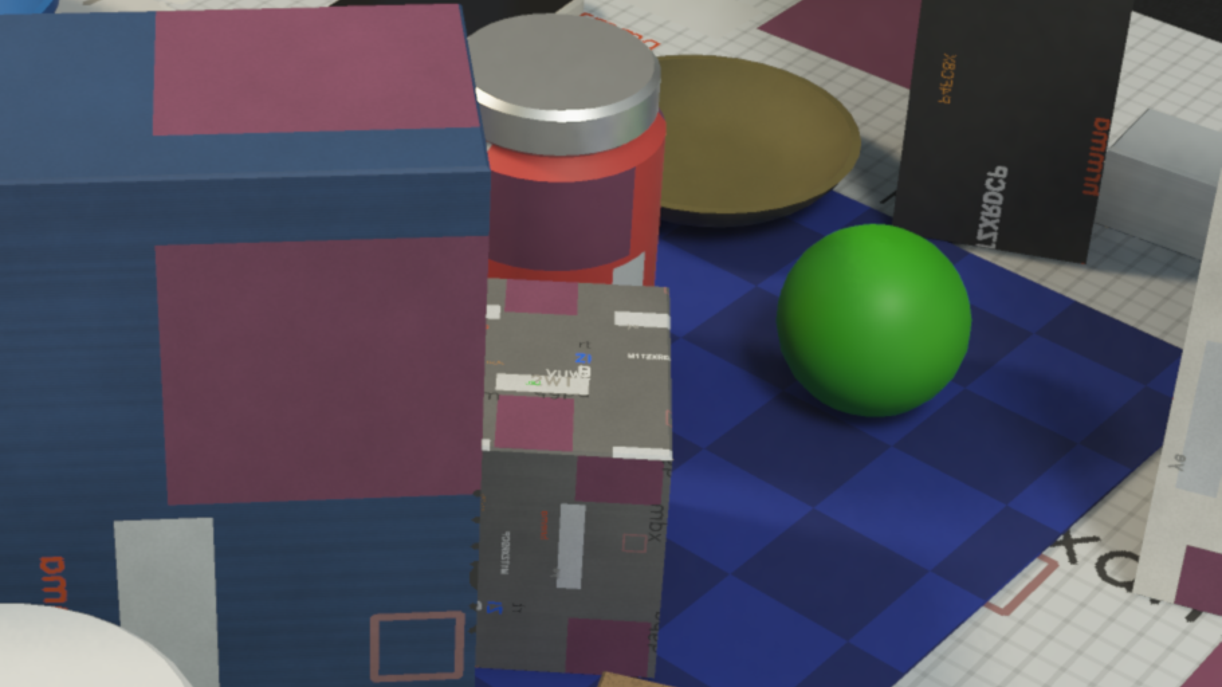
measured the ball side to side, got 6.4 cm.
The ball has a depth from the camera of 85.6 cm.
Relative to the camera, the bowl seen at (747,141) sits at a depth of 103.9 cm.
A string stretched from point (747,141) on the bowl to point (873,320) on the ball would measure 19.4 cm.
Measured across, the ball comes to 6.4 cm.
